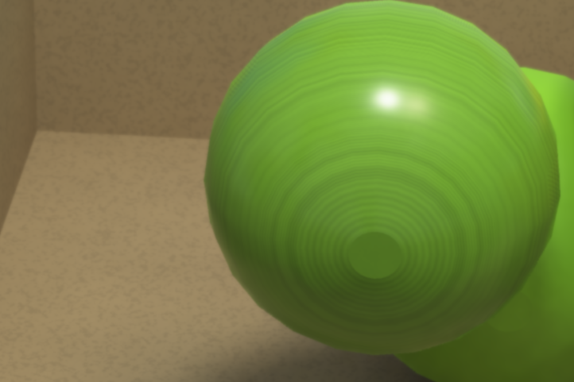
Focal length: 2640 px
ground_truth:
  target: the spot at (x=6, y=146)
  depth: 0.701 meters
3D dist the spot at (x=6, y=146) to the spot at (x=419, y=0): 0.12 meters
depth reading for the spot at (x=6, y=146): 0.701 meters
